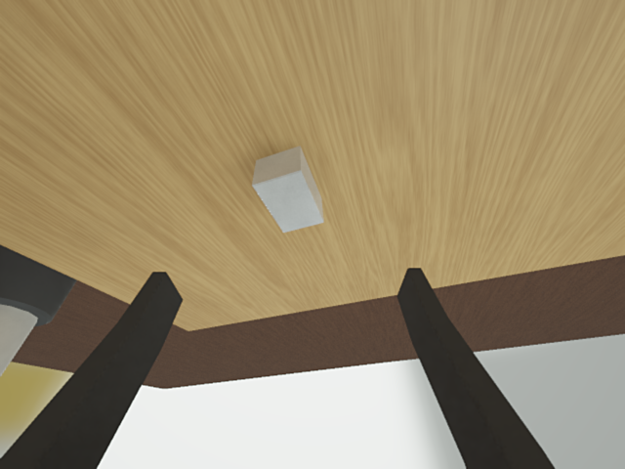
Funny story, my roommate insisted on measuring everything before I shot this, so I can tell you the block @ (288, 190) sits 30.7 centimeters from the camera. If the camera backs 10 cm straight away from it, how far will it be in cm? 40.7
